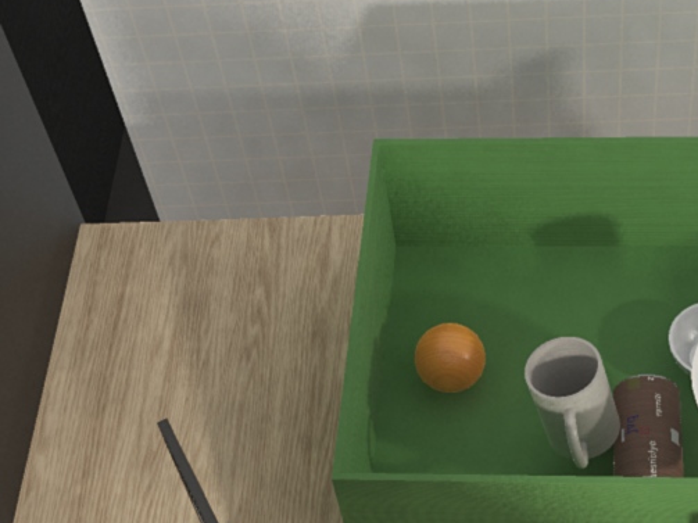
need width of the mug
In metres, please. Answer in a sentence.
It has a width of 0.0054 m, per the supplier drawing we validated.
0.0054 m can't be right. It looks like about 0.07 m.
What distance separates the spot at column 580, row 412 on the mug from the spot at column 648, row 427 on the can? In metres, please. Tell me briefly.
Somewhere around 0.09 m.
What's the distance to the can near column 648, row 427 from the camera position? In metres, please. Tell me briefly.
1.36 m, roughly.
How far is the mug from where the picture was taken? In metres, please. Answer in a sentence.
The camera is 1.31 m from the mug.
